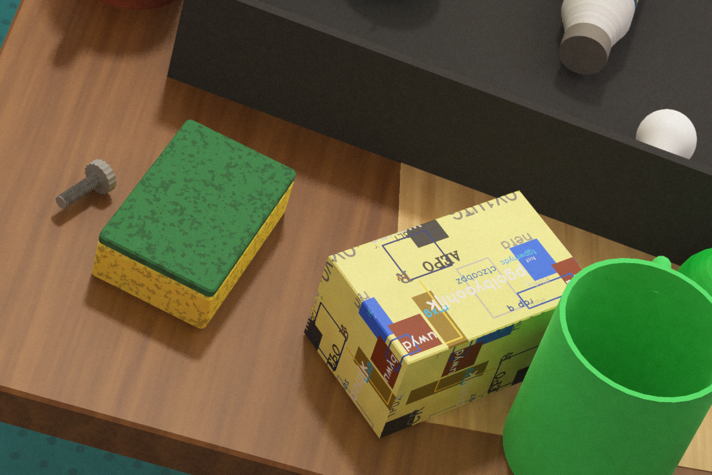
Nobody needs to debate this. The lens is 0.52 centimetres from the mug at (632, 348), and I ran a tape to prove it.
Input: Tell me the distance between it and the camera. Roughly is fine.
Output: It looks closer to 118 centimetres, so I'd double-check that 0.52 centimetres.
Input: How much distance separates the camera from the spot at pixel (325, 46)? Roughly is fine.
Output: Approximately 125 centimetres.
